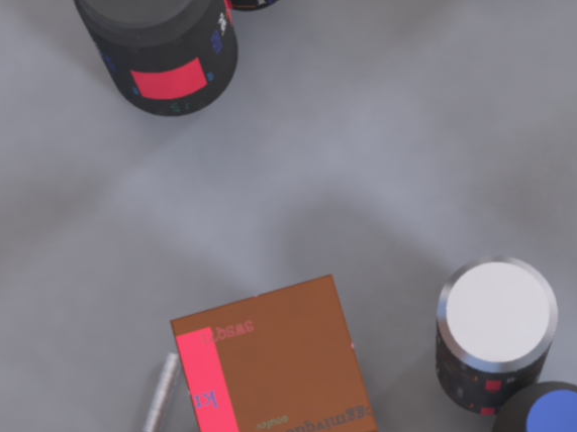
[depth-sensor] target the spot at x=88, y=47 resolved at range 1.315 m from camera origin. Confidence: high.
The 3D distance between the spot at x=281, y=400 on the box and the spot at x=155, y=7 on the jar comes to 0.283 m.
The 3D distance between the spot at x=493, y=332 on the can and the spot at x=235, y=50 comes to 0.323 m.
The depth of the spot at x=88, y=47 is 1.315 m.
